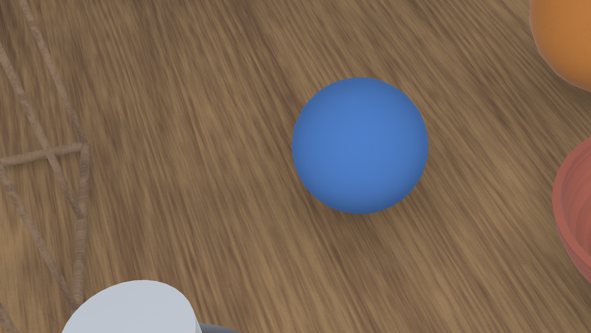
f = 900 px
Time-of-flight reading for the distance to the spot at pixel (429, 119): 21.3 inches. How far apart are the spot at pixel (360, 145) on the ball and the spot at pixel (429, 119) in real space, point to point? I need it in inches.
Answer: ~4.3 inches.
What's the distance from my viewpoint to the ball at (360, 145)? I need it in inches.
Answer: ~17.5 inches.
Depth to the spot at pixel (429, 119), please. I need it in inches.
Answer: 21.3 inches.
